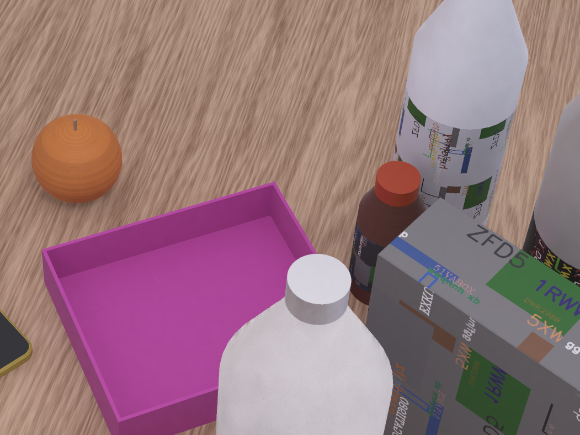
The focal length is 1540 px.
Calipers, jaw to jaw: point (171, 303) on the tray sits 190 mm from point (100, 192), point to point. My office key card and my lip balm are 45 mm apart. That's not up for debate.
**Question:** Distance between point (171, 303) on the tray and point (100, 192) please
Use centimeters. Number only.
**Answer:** 19

